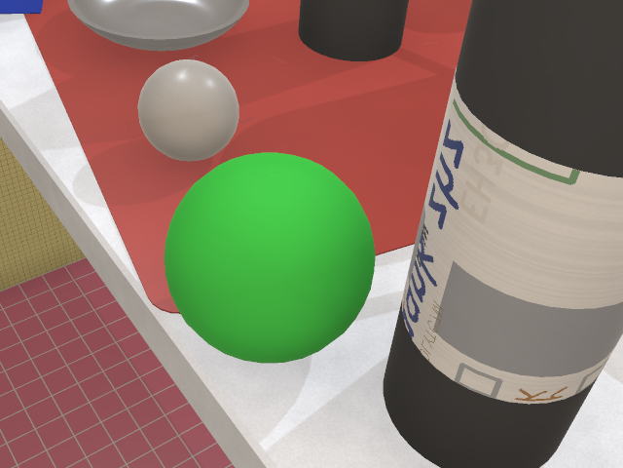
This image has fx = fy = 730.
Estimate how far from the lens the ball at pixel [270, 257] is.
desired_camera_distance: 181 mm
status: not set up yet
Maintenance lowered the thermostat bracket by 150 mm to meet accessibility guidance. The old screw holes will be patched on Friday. I'd say 199 mm.
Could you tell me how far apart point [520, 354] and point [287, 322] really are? Approximately 64 mm.
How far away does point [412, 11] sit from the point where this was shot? 449 mm from the camera.
